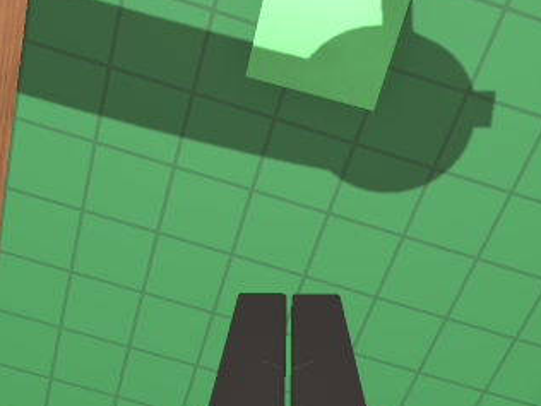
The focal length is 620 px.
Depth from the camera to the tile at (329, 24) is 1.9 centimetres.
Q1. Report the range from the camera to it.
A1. That 1.9 centimetres doesn't fit this picture. I'd estimate 33 centimetres.

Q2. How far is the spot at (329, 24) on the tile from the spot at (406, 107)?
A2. I'd say 6.8 centimetres.

